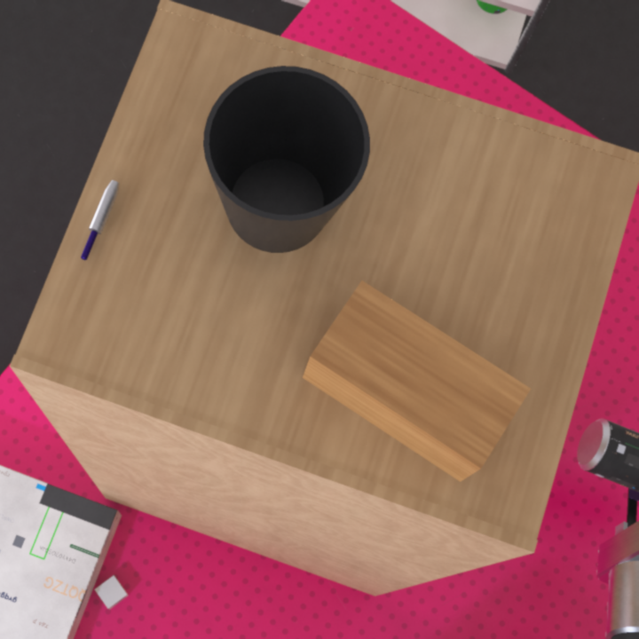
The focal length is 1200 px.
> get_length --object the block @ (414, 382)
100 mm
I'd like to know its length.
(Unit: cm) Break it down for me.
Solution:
Actual size ≈ 10.0 cm, as given
So the length is 10.0 cm.
